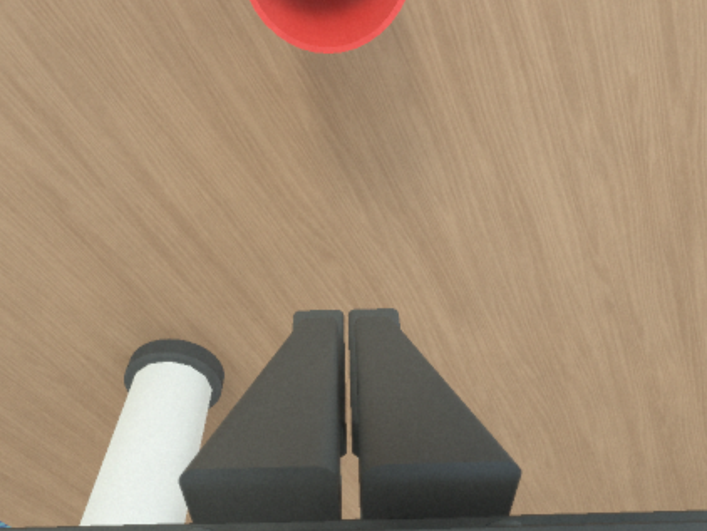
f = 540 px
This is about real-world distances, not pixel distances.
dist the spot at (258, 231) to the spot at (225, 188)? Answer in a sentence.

A straight line from the spot at (258, 231) to the spot at (225, 188) would be 4.4 cm long.

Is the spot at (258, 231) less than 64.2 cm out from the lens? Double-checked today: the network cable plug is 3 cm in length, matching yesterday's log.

yep

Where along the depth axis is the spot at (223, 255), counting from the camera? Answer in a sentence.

The spot at (223, 255) has a depth from the camera of 43.6 cm.

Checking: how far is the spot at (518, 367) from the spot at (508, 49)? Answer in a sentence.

Measured point to point, the spot at (518, 367) and the spot at (508, 49) are 30.8 cm apart.

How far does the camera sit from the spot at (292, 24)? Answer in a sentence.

Along the camera's viewing axis, the spot at (292, 24) is 27.2 cm out.

